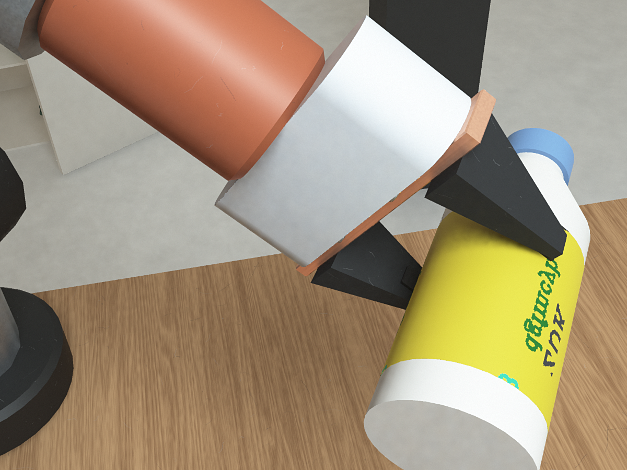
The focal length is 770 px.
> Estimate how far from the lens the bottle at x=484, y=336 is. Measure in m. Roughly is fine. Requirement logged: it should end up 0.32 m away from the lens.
0.24
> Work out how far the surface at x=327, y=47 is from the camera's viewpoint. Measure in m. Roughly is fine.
2.21
